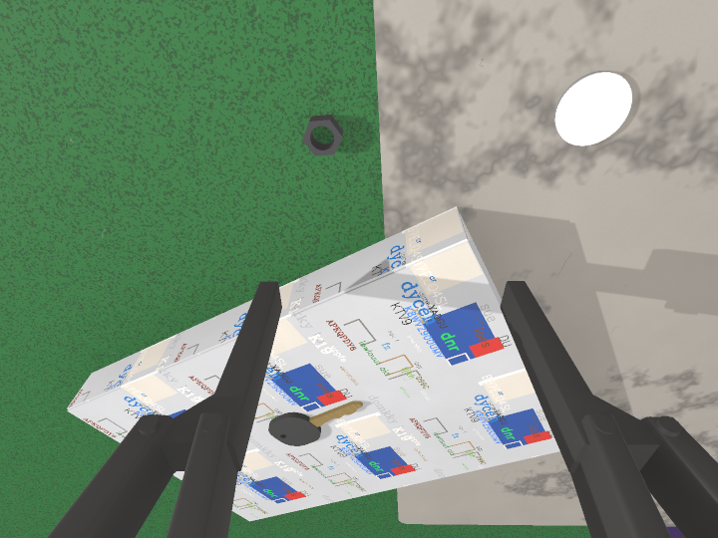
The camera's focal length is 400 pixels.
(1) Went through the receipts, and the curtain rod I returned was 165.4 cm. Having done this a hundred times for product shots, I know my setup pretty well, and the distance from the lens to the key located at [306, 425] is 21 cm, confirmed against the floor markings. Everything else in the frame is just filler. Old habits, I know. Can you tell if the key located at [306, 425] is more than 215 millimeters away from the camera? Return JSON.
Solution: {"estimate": false}
